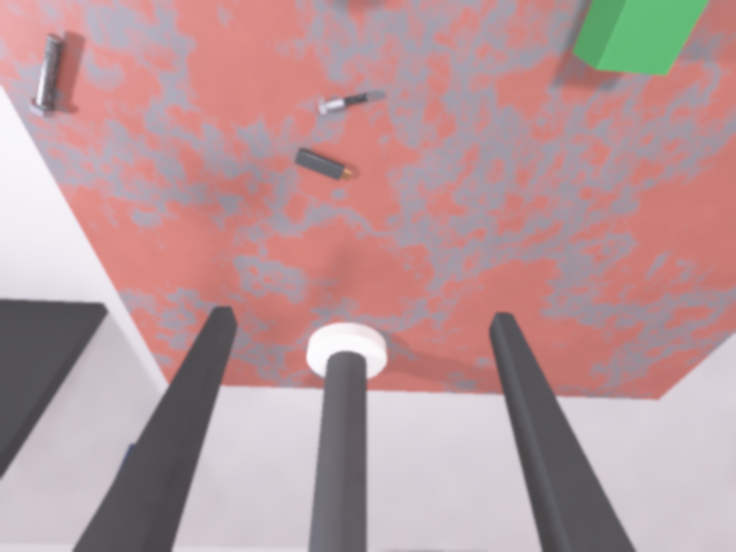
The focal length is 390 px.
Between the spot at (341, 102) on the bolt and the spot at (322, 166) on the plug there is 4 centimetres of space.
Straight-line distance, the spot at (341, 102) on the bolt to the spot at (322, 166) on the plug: 4 centimetres.
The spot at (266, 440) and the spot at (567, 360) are 163 centimetres apart.
